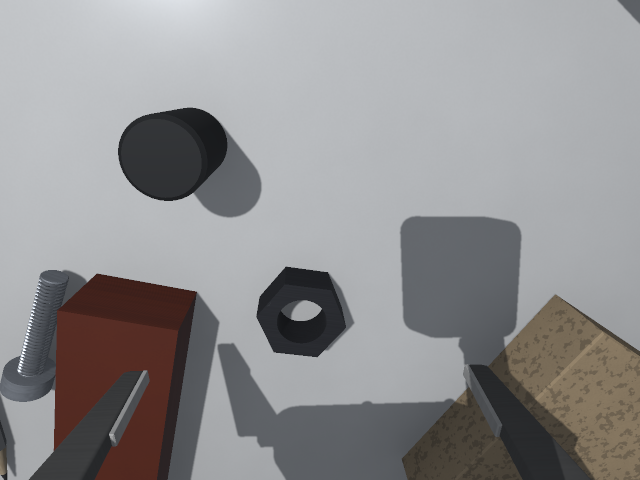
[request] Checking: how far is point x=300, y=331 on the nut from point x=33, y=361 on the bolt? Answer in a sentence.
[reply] My estimate is 11.1 cm.
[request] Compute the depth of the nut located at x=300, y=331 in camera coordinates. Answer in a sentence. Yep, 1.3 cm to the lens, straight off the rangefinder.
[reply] I think there's been a mix-up: it looks like 17.4 cm, not 1.3 cm.
